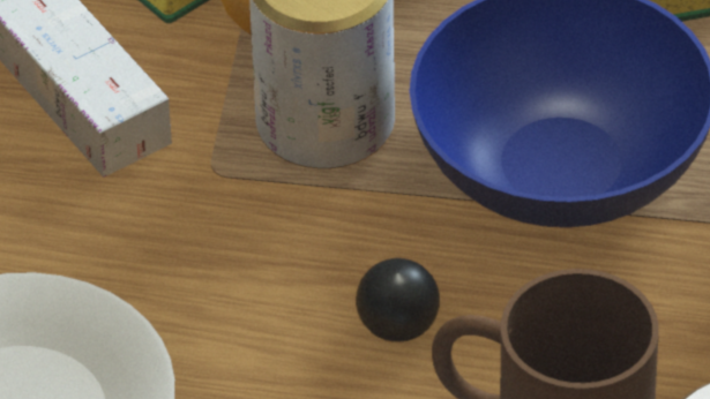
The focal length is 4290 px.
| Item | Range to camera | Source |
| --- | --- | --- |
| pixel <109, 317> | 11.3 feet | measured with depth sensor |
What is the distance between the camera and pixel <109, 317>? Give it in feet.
11.3 feet.
